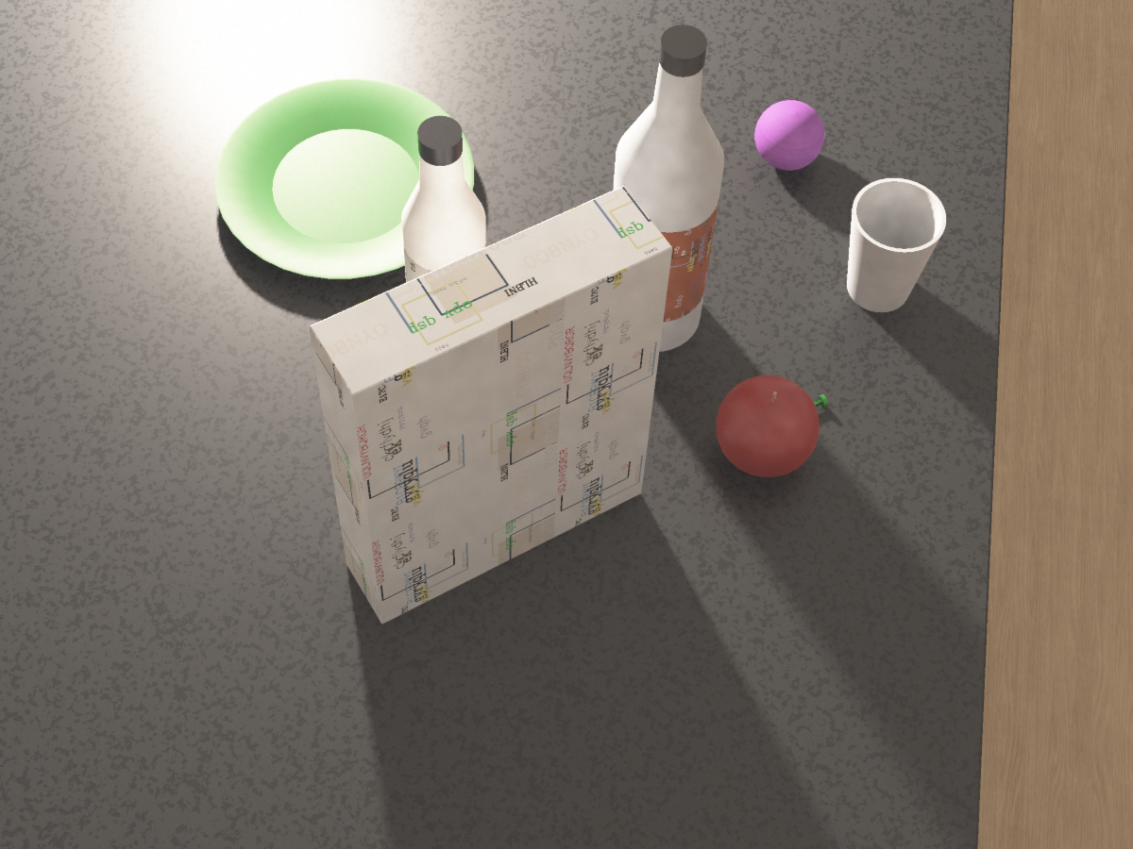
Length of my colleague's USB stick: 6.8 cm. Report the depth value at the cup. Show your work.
True size ≈ 10.5 cm
Edges: (892, 311), (901, 178)
Apparent size = sqrt((901 - 892)^2 + (311 - 178)^2) = 133 px
Focal length ≈ 1840 px
Distance from the camera = focal length * true size / apparent size = 1840 * 10.5 / 133 = 145.3 cm
